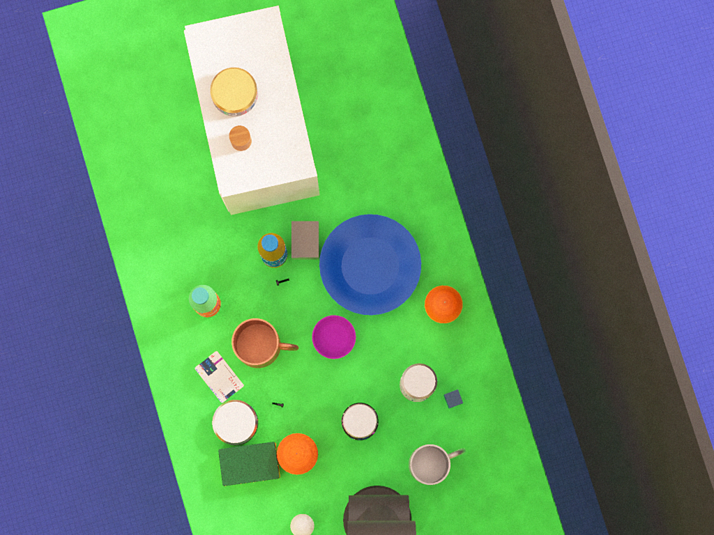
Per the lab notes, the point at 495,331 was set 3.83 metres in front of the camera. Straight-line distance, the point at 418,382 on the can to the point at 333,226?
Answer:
Straight line: 0.47 metres.
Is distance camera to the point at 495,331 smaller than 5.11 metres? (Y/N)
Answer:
Y
